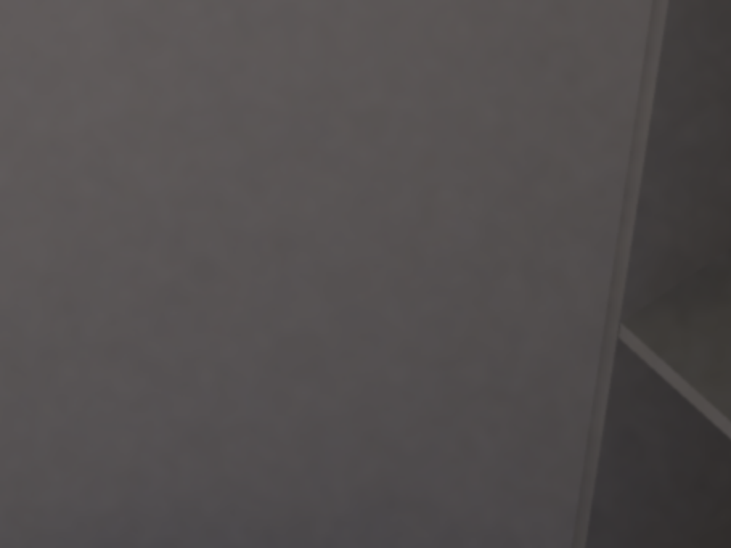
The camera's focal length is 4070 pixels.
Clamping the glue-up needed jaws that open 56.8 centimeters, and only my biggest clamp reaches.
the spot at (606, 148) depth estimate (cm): 95
